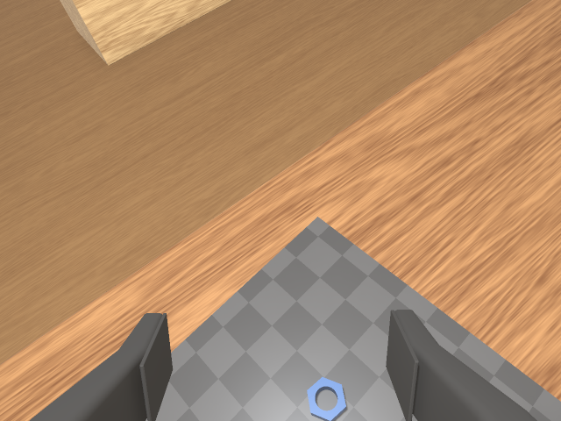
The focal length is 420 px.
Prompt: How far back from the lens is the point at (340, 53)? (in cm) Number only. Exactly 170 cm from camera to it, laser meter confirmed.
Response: 170

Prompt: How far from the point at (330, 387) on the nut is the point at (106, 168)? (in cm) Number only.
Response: 133.9

